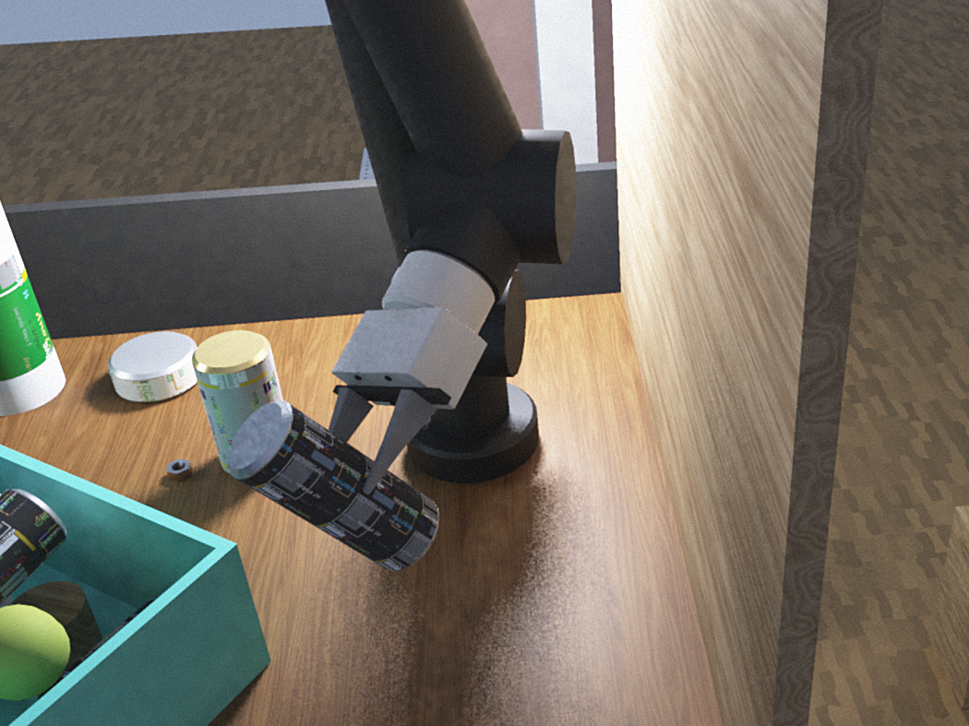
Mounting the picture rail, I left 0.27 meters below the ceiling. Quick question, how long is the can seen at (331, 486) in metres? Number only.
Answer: 0.14
